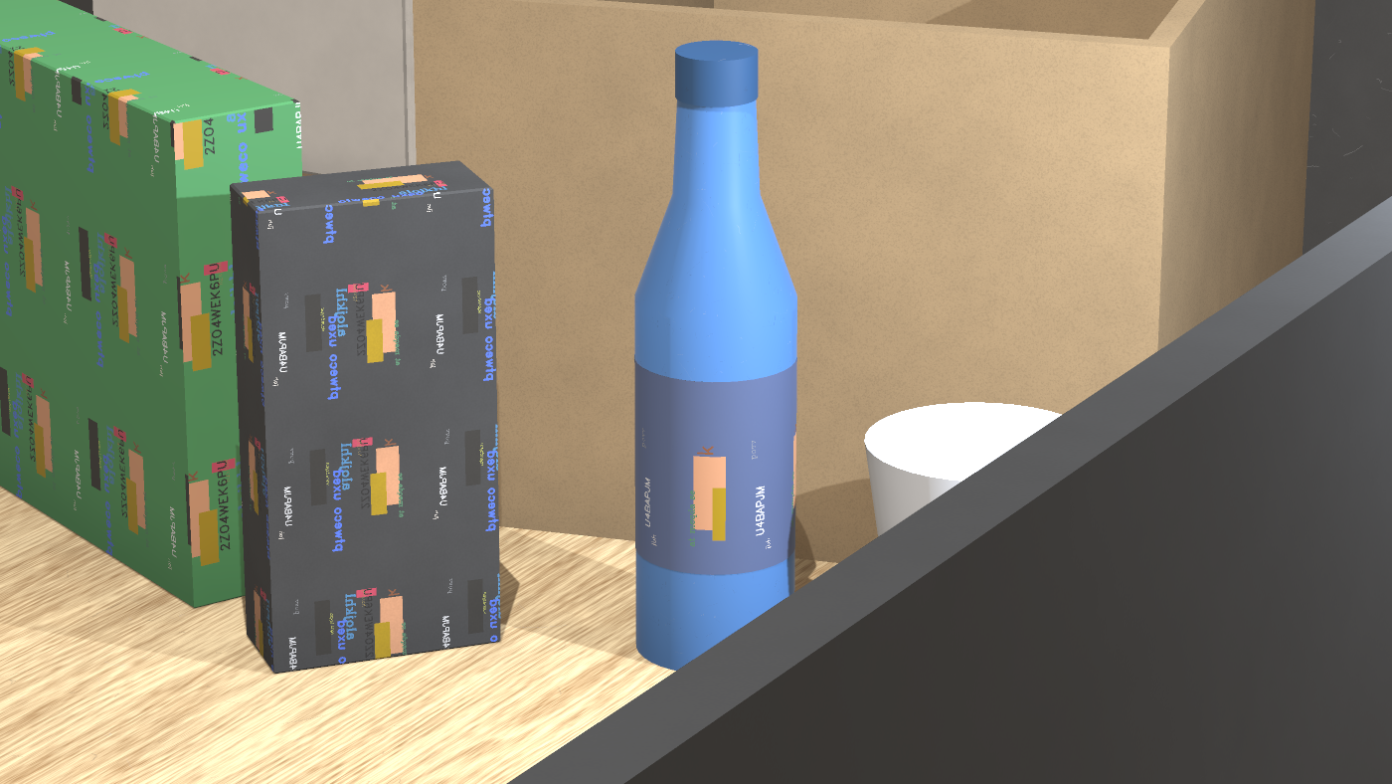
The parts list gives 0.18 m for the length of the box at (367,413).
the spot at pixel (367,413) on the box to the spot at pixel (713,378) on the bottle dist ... 0.13 m
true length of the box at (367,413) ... 0.18 m
